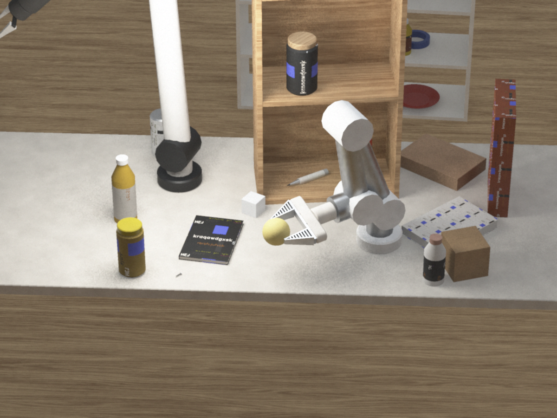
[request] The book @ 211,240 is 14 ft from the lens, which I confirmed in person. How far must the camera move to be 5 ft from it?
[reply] 9 ft
